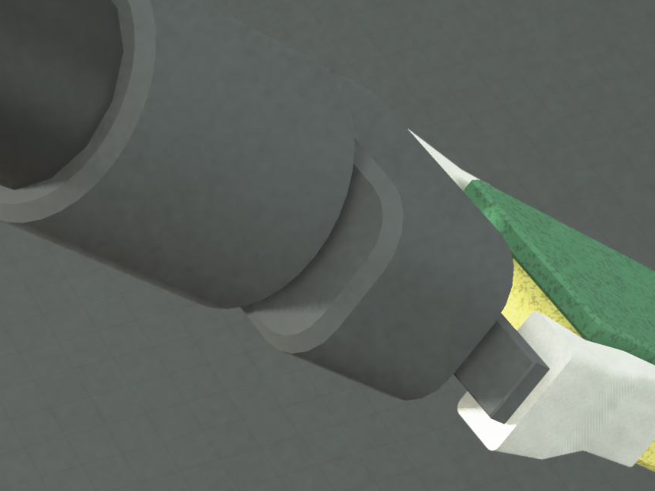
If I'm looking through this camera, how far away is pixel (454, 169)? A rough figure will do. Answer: Roughly 32 inches.
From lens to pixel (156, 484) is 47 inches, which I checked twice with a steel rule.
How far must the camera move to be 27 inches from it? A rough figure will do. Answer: It works out to 20 inches.
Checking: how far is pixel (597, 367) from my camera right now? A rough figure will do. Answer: The camera is 27 inches from pixel (597, 367).
